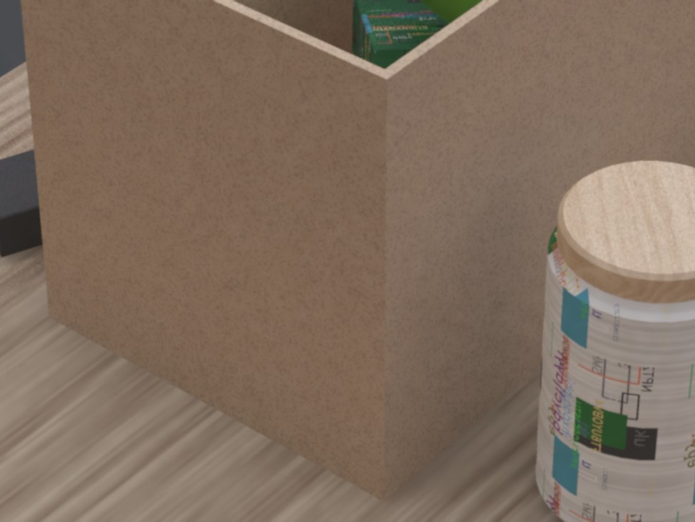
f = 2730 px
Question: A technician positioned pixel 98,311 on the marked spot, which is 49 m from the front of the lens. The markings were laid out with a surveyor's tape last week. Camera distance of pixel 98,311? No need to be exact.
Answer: That 49 m doesn't fit this picture. I'd estimate 49 inches.

